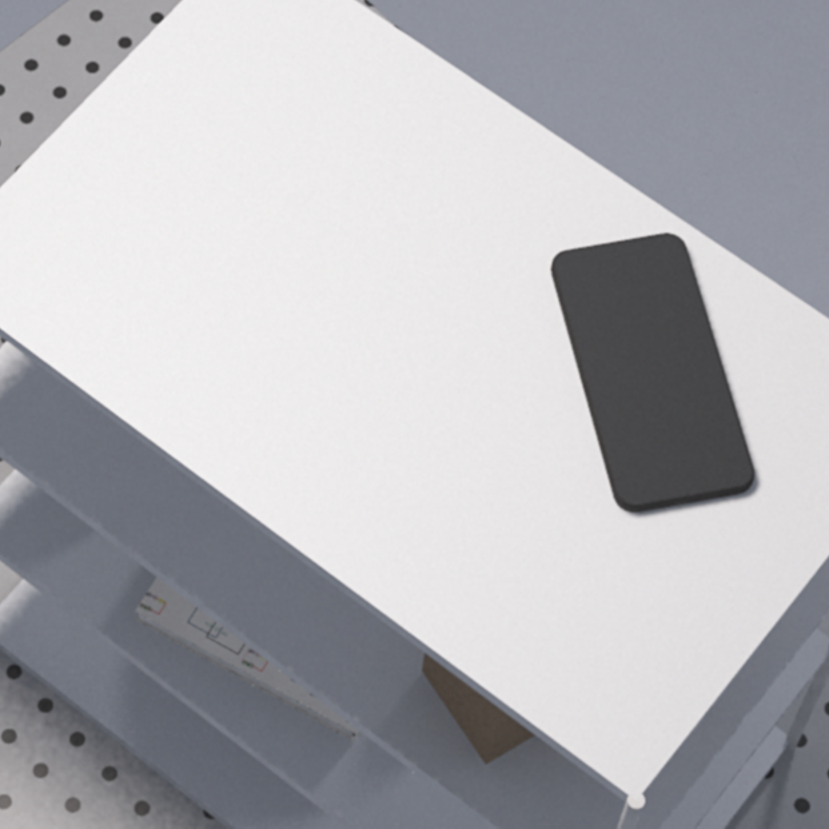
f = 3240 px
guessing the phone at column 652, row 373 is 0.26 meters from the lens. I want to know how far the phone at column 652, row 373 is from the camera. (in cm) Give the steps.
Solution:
Real size ≈ 7.3 cm
Edge pixels: (583, 391), (718, 353)
Size in pixels = √((718 − 583)² + (391 − 353)²) = 140 px
Depth = focal length × real size ÷ size in pixels = 3240 × 7.3 ÷ 140 = 168.9 cm
